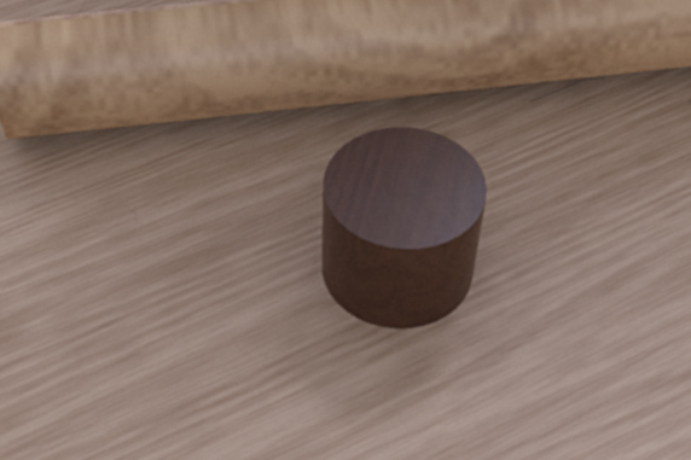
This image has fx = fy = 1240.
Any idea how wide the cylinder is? About 29 mm.
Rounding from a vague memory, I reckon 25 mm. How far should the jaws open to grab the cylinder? About 29 mm.
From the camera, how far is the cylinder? About 223 mm.
